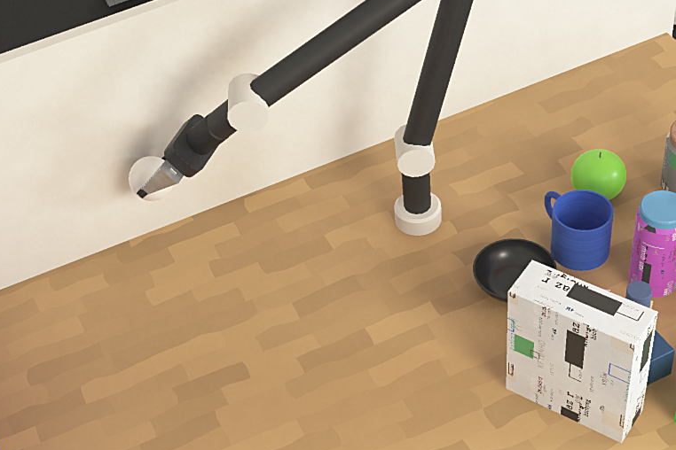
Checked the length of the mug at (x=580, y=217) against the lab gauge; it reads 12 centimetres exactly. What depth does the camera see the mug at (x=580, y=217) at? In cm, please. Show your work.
Physical span = 12.0 cm (as stated)
Edges: (578, 189), (581, 270)
Span in pixels = sqrt((581 - 578)^2 + (270 - 189)^2) = 81 px
Focal length ≈ 1240 px
Distance = focal length * physical span / span in pixels = 1240 * 12.0 / 81 = 183.7 cm
